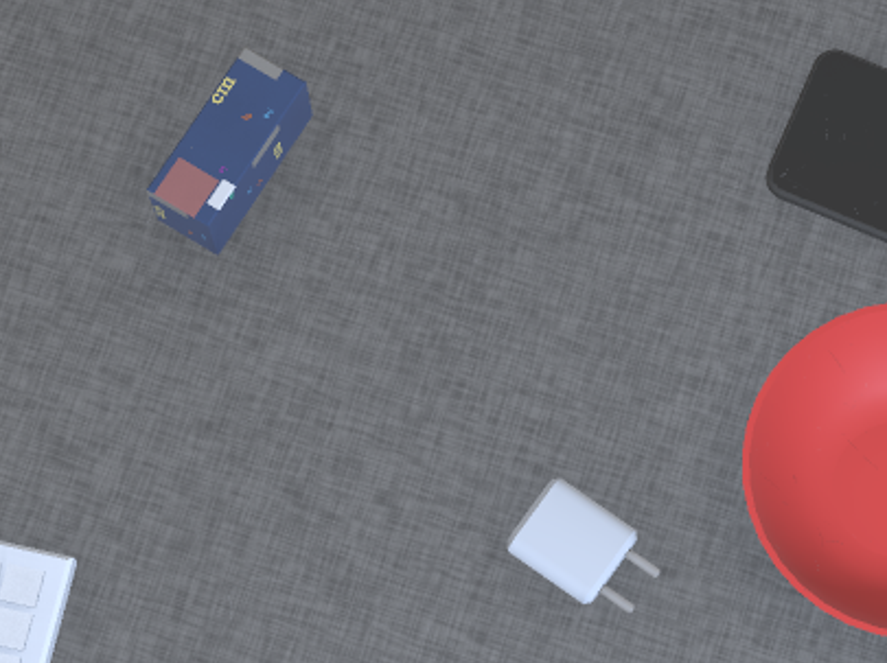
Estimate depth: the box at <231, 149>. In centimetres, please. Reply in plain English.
The distance between the lens and the box at <231, 149> is 113.3cm.
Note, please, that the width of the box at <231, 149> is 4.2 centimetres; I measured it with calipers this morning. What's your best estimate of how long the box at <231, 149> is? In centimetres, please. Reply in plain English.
Along its longest axis, the box at <231, 149> measures 8.4cm.
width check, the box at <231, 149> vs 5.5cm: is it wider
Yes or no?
no
